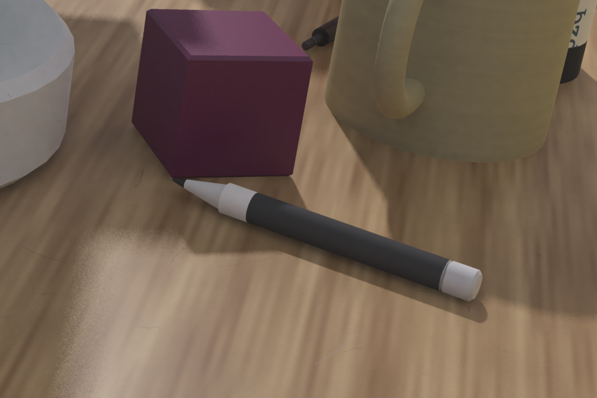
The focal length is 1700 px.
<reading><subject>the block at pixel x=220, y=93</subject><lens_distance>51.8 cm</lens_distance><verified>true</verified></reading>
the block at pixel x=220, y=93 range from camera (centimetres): 51.8
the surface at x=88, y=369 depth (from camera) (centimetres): 41.8
